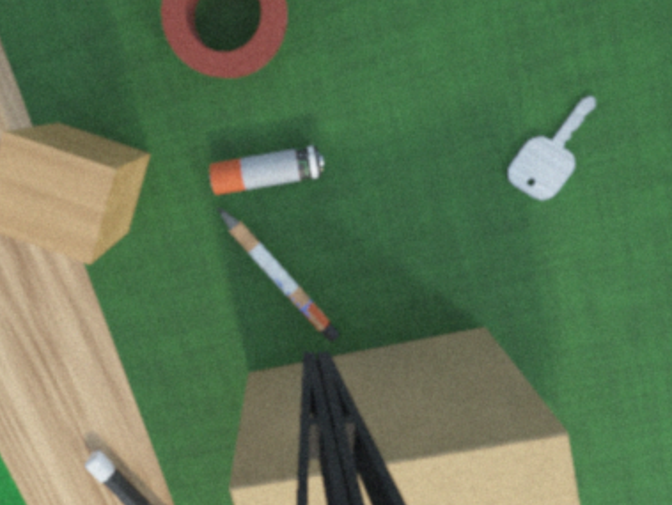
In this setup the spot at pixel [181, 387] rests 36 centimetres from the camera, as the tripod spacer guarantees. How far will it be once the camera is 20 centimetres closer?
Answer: Going by the figure you gave, it's 16 centimetres.
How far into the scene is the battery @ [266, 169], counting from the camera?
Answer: The distance between the lens and the battery @ [266, 169] is 30.1 centimetres.
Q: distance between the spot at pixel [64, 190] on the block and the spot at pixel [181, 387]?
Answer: The 3D distance between the spot at pixel [64, 190] on the block and the spot at pixel [181, 387] comes to 16.7 centimetres.
